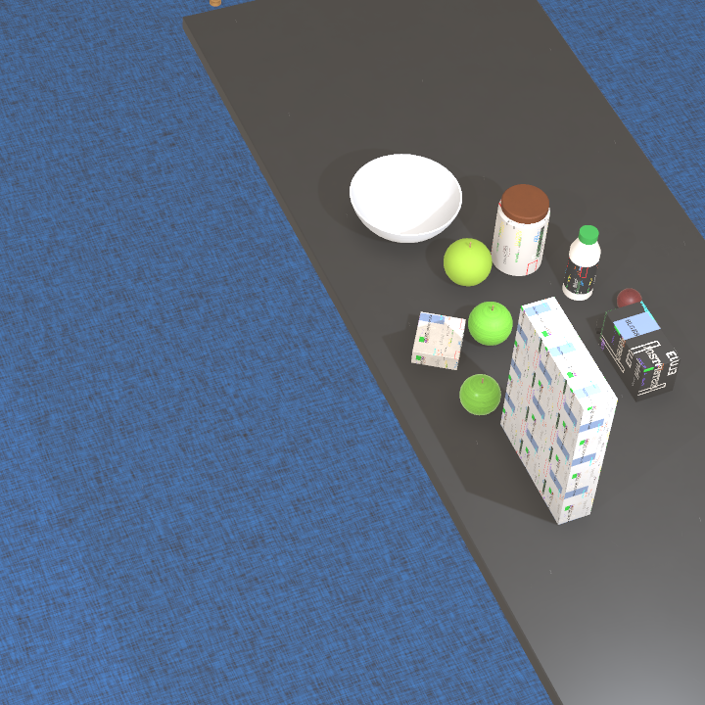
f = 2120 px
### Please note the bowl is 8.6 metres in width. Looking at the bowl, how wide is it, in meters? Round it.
Roughly 0.2 metres. The 8.6 metres figure must have the wrong number or unit.

